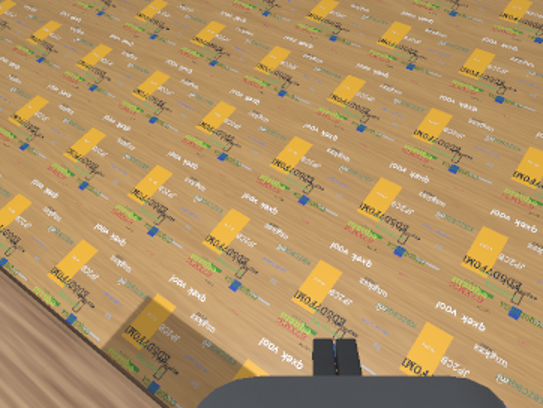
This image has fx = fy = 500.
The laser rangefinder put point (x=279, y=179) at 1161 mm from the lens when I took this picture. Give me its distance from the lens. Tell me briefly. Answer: The z-distance from the camera to point (x=279, y=179) is 1161 mm.
